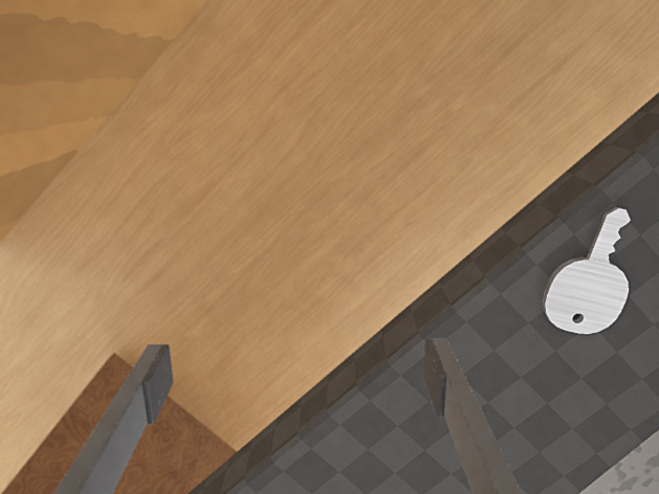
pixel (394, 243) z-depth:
41.8 in
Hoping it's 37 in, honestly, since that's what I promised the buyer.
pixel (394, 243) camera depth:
41.8 in
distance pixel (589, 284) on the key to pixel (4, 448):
55.5 in
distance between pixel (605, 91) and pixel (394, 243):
18.4 in
